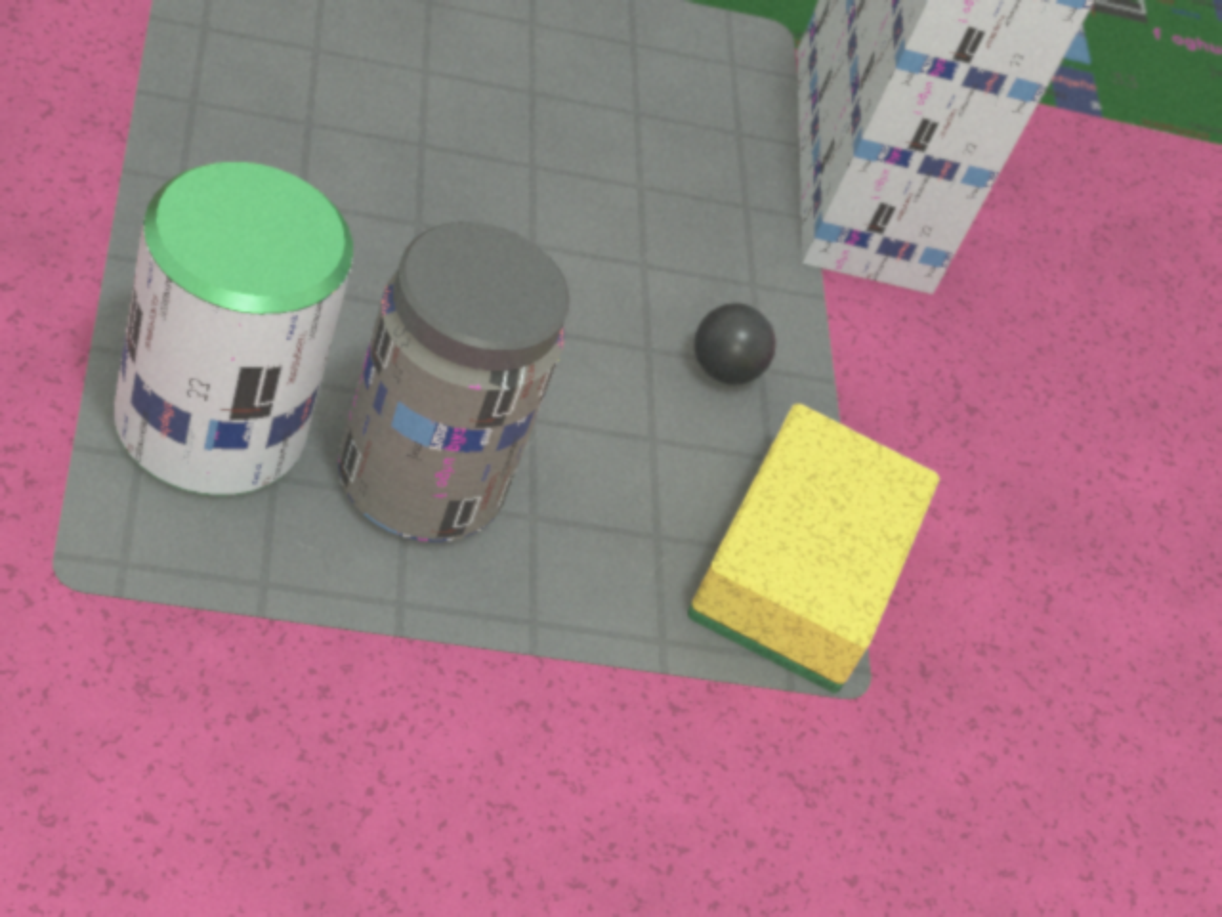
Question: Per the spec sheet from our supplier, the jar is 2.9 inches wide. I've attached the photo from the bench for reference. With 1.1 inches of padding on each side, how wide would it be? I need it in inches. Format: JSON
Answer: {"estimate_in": 5.1}

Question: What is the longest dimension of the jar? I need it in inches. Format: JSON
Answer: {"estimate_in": 5.5}

